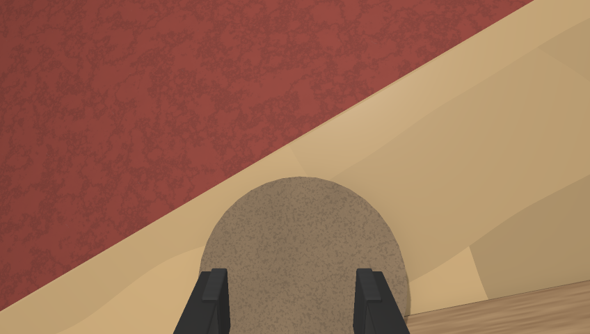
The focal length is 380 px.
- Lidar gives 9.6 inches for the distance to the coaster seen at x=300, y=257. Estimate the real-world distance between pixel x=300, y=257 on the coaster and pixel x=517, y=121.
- It comes to 6.3 inches.
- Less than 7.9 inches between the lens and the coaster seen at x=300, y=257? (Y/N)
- N
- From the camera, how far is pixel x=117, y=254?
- 11.3 inches from the camera.
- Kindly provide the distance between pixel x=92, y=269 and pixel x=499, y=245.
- It comes to 11.1 inches.
